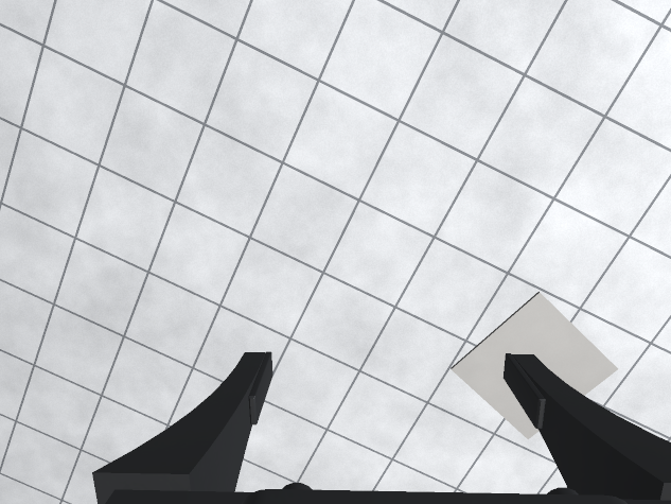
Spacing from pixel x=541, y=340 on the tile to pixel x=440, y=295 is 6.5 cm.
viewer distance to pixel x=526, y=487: 28.4 cm
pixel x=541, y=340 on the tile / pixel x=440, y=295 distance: 6.5 cm
